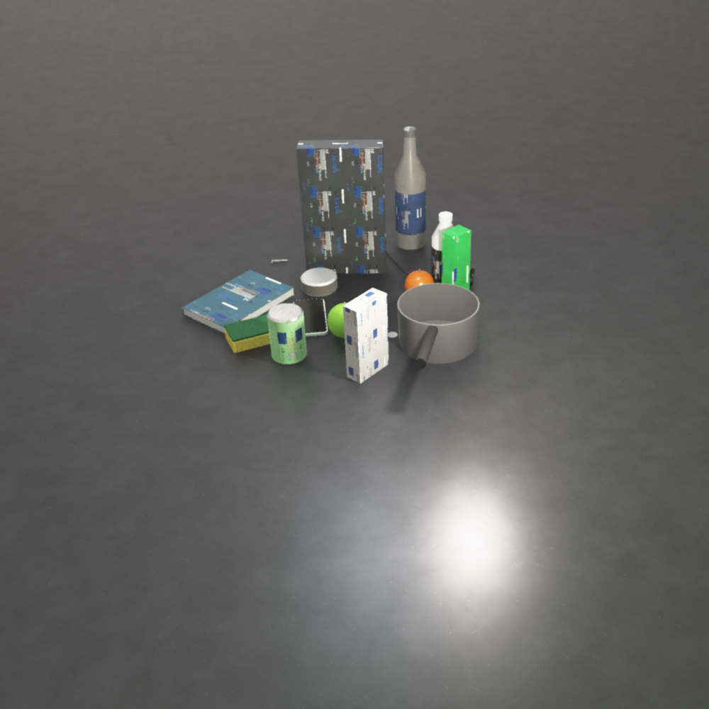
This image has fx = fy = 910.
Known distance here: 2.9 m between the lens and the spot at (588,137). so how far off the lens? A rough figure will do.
According to the information above, 2.9 m.
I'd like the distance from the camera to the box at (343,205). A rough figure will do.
The depth is 2.1 m.
